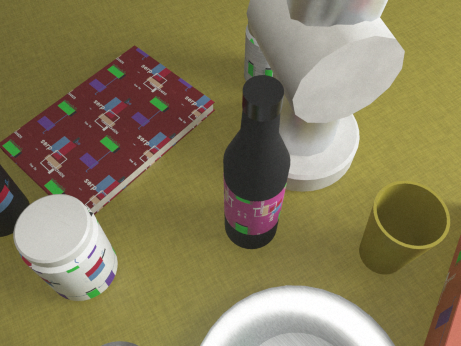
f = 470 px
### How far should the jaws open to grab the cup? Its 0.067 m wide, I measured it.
0.067 m

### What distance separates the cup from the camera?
0.493 m

